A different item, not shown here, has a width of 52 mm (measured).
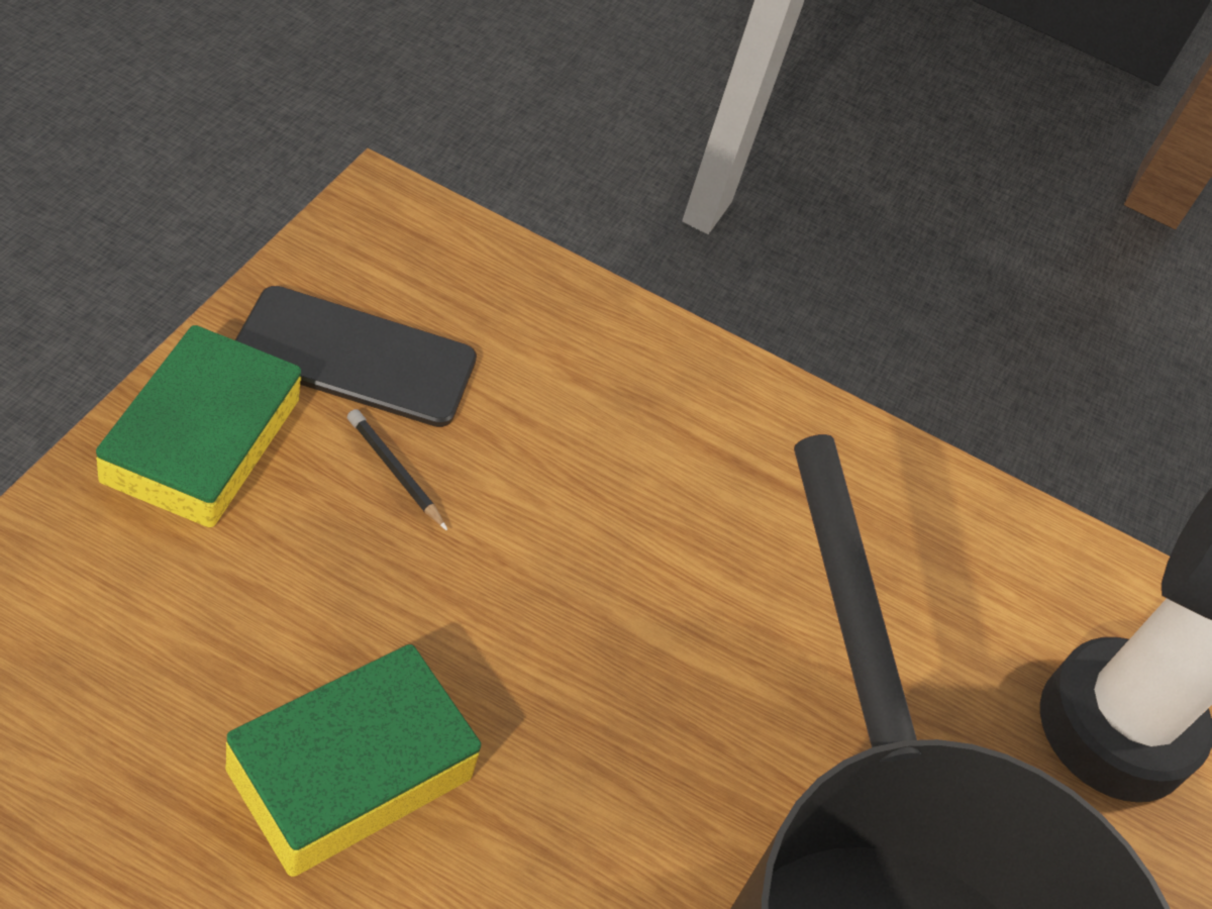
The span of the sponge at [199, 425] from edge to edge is 77 mm.
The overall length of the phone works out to 143 mm.
